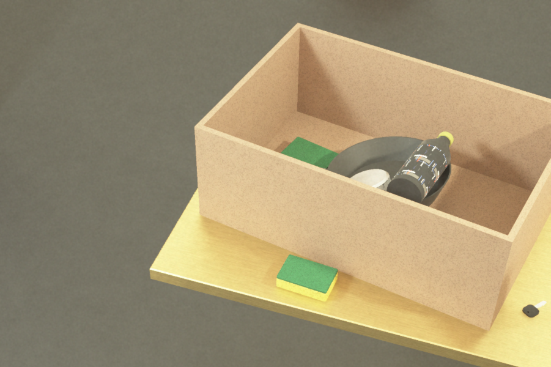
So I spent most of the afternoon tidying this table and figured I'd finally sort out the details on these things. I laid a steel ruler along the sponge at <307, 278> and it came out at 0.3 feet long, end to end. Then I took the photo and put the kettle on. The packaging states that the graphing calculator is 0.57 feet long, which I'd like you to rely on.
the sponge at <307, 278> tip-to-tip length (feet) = 0.3
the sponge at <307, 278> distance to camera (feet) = 5.2
